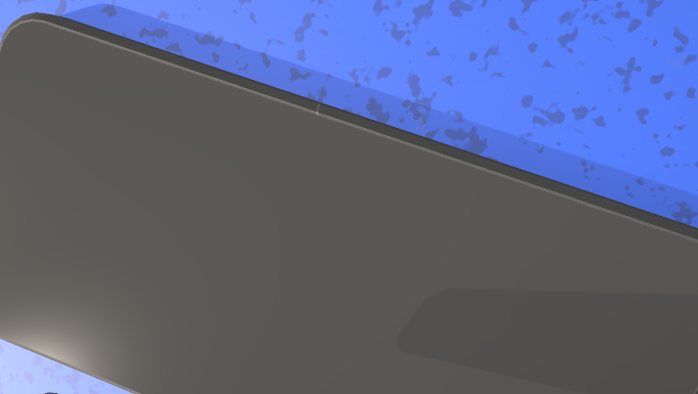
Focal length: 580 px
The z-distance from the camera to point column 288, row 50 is 11.8 centimetres.
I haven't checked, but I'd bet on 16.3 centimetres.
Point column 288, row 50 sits 11.8 centimetres from the camera.
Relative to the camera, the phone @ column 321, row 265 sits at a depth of 11.5 centimetres.
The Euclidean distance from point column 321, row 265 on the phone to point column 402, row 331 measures 2.1 centimetres.
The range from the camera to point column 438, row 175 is 10.8 centimetres.
